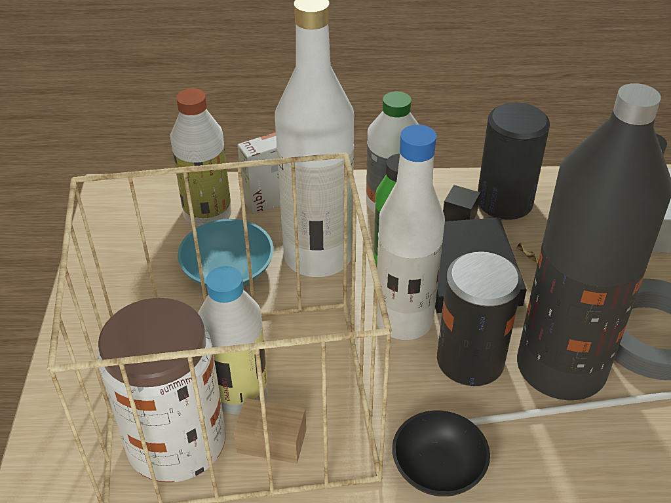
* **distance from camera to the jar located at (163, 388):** 65.7 centimetres.
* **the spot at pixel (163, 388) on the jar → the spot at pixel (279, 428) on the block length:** 13.2 centimetres.
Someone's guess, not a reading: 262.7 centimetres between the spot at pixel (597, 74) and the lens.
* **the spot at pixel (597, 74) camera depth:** 259.6 centimetres.
